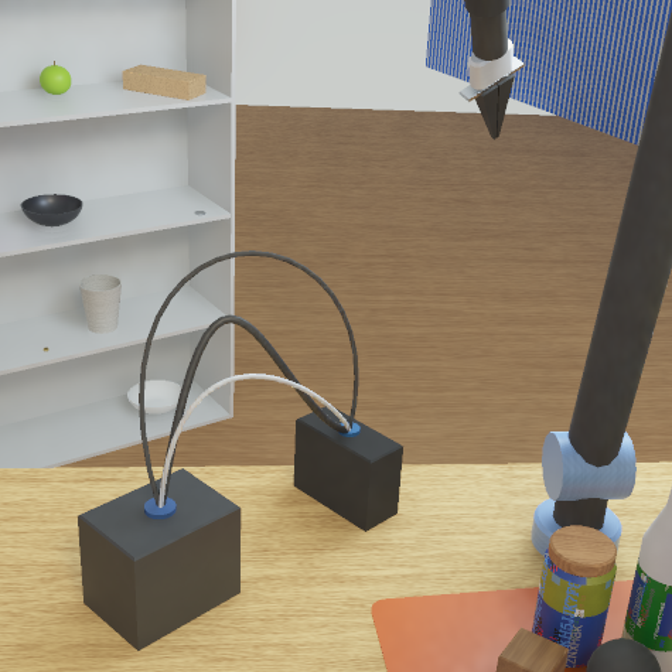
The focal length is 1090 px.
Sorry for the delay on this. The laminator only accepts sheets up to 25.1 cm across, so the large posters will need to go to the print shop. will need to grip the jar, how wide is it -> 6.3 cm, roughly.
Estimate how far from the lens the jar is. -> The depth is 98.2 cm.
